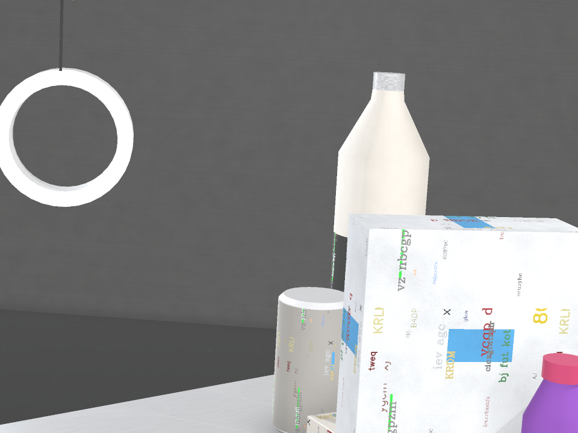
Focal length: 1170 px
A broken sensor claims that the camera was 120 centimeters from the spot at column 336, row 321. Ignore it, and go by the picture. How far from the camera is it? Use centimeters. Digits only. 99.1
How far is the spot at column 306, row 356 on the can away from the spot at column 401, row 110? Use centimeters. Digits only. 26.3
